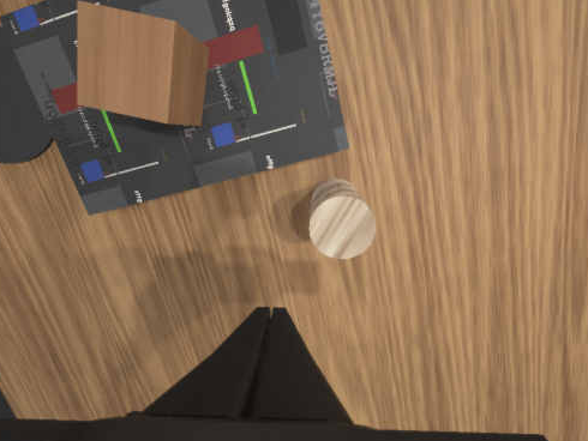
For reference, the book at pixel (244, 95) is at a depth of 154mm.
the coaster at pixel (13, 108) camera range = 192mm
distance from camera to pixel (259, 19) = 144mm
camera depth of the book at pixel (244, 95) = 154mm
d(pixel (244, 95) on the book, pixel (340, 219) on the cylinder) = 81mm
